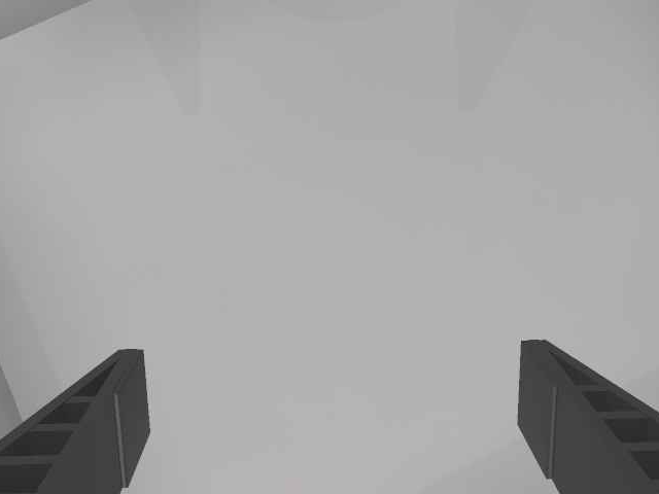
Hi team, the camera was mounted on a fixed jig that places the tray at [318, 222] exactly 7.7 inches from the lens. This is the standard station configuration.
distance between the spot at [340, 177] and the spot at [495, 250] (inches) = 1.6
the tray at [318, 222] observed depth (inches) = 7.7
